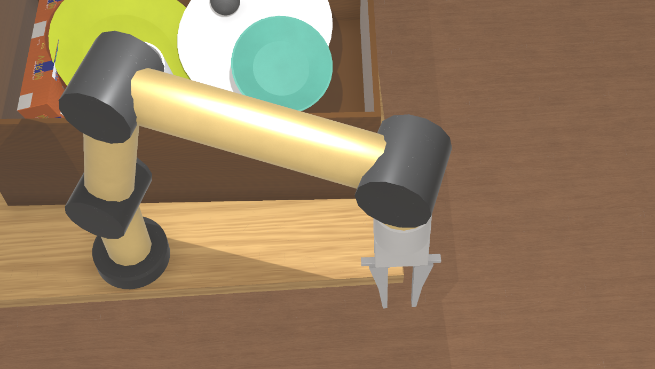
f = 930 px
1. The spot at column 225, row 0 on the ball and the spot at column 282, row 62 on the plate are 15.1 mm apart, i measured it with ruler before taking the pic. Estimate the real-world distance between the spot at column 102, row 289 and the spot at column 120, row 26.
About 42.2 cm apart.
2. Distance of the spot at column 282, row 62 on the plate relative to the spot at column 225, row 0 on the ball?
About 15.1 cm, going by the photo. Is 15.1 mm a typo?
